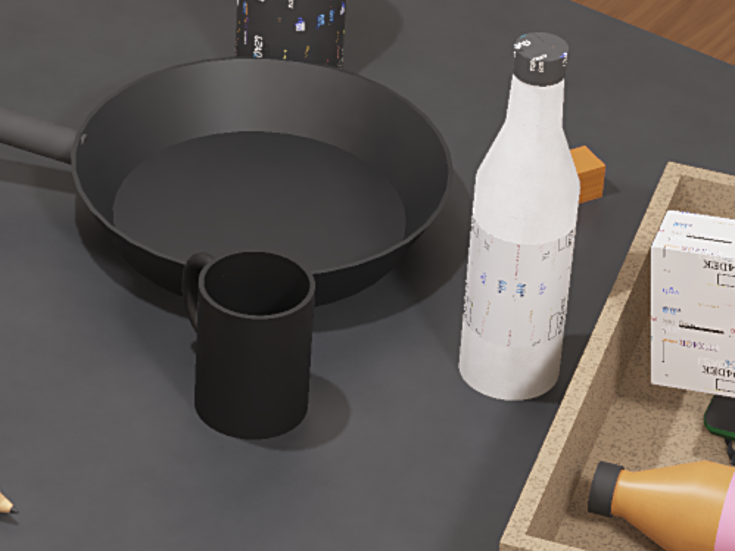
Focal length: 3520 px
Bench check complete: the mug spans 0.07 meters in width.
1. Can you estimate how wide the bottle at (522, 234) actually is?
0.06 meters.
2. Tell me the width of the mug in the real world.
0.07 meters.
